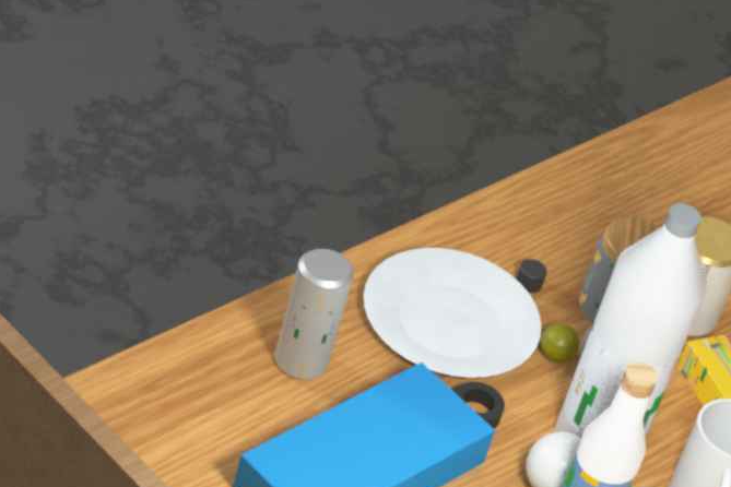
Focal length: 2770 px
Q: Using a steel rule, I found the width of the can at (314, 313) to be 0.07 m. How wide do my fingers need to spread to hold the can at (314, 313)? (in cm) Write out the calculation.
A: Actual size ≈ 7.0 cm (given)
So the width is 7.0 cm.
